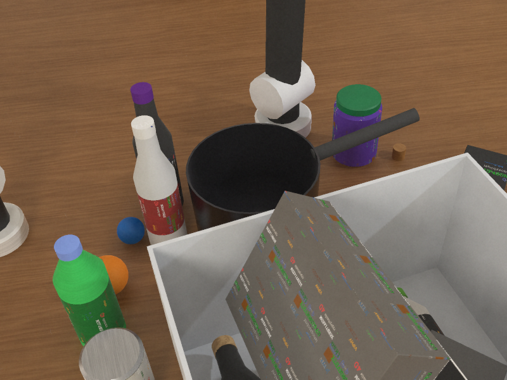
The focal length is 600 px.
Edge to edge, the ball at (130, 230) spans 41 mm.
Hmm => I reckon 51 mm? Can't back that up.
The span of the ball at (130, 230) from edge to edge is 41 mm.
